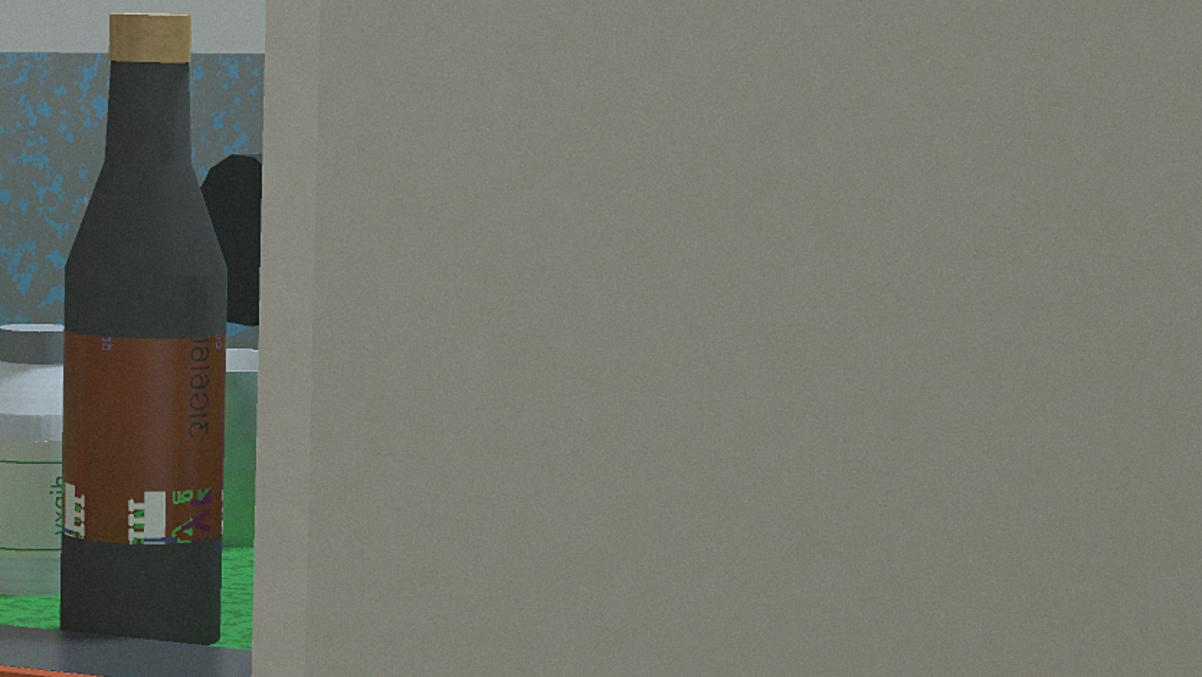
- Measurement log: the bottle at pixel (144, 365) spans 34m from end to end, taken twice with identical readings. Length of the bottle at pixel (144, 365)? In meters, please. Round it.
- It looks closer to 0.2m, so I'd double-check that 34m.
